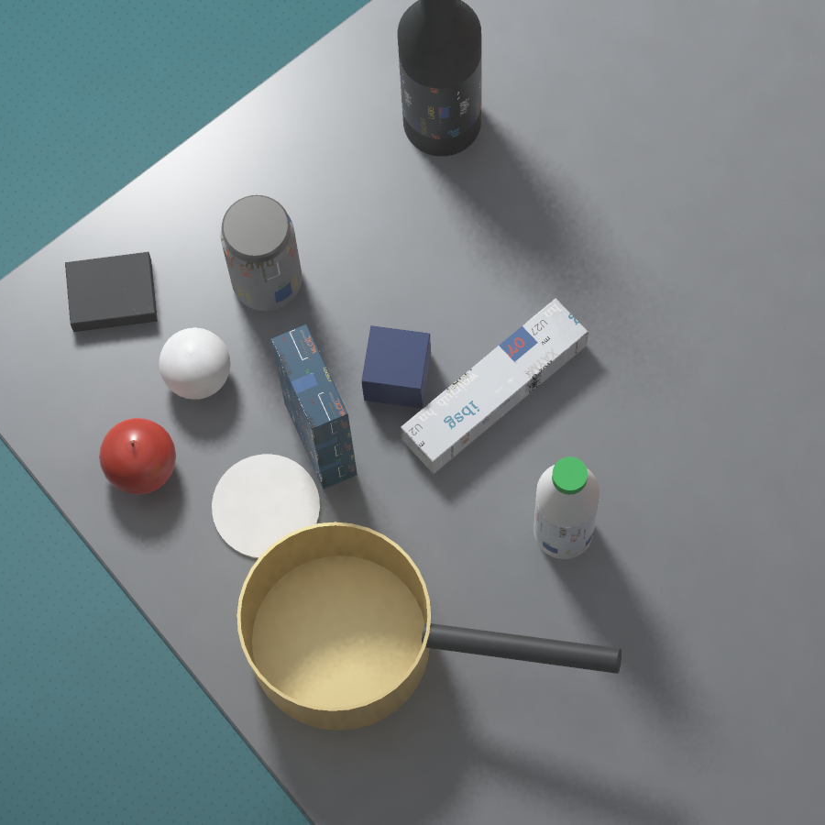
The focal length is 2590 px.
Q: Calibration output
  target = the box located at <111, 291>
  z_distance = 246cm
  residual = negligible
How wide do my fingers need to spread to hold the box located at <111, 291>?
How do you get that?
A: Distance from the camera ≈ 246.0 cm, as given
Edges: (68, 297), (153, 286)
Apparent span = √((153 − 68)² + (297 − 286)²) = 86 px
Physical span = distance from the camera × apparent span ÷ focal length = 246.0 × 86 ÷ 2590 = 8.2 cm
